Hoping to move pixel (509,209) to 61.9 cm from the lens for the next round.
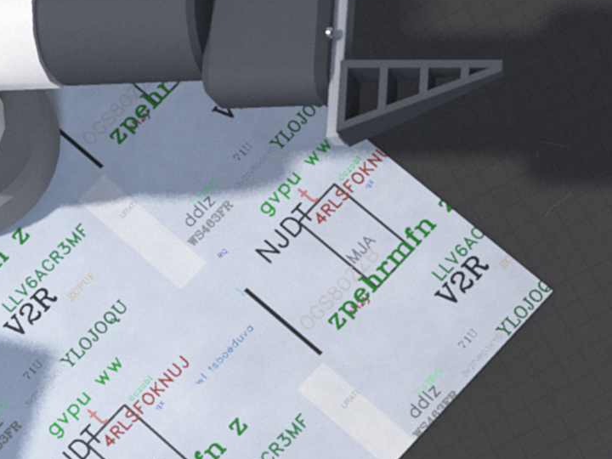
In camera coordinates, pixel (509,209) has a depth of 134.1 cm.
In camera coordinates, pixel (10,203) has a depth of 134.4 cm.
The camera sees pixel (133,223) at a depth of 136.1 cm.
